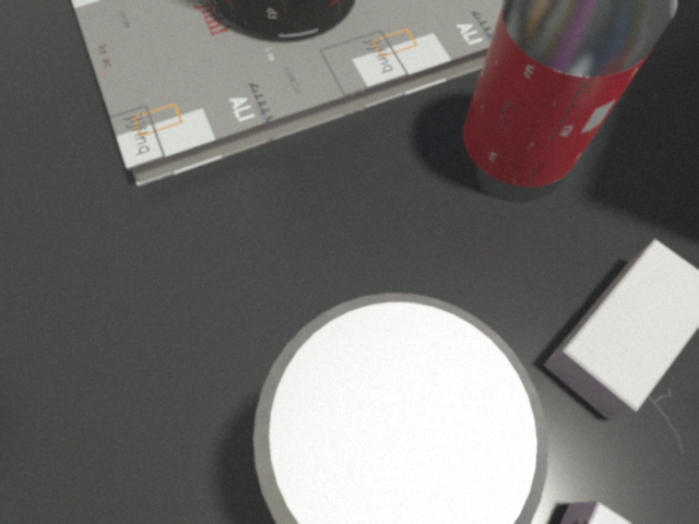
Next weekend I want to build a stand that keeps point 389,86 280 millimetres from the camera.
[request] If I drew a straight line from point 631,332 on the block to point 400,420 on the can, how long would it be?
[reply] 152 millimetres.
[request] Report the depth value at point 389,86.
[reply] 303 millimetres.
